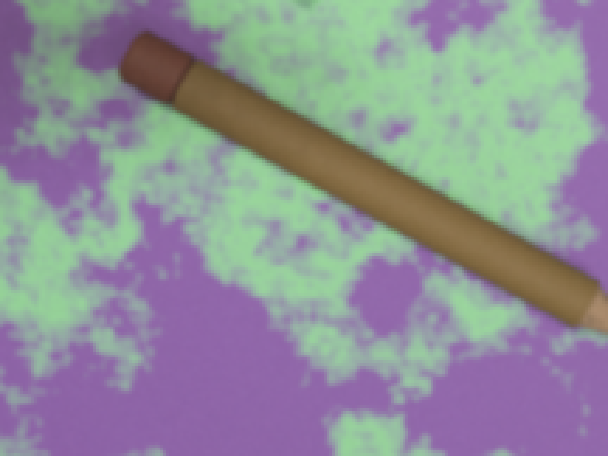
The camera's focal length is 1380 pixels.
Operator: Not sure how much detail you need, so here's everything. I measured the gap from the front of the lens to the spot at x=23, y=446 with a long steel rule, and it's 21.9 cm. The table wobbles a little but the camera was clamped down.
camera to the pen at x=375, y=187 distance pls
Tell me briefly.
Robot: Depth: 19.1 cm.
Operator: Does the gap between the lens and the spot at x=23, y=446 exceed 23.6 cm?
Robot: no
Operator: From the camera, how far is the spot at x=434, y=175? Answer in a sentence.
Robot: The camera is 19.7 cm from the spot at x=434, y=175.
